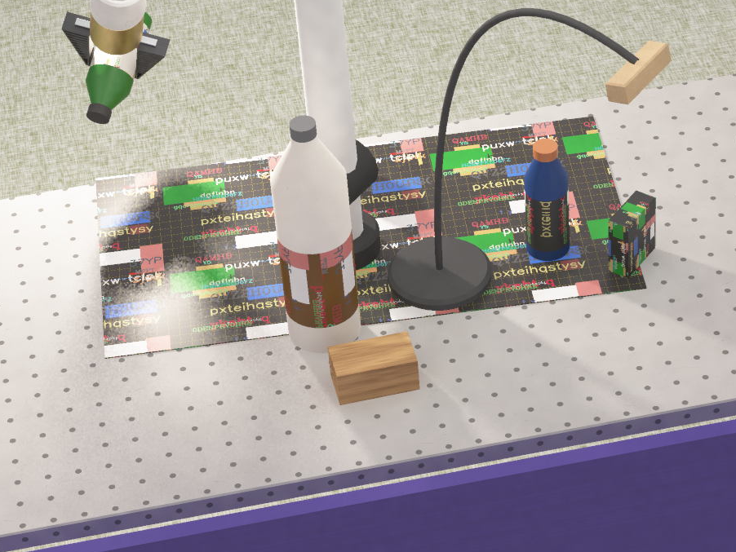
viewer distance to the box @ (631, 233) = 295 cm
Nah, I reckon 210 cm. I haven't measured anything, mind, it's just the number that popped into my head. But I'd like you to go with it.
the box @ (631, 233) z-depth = 295 cm
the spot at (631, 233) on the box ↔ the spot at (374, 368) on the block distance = 37 cm
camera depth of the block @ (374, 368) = 283 cm
